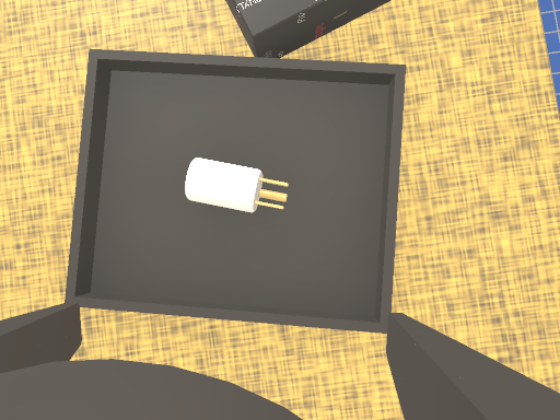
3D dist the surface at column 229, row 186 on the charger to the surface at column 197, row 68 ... 7.6 centimetres.
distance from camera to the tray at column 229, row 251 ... 25.9 centimetres.
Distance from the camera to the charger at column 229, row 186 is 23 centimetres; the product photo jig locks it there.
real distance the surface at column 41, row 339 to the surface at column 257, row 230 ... 14.5 centimetres.
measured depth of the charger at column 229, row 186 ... 23 centimetres.
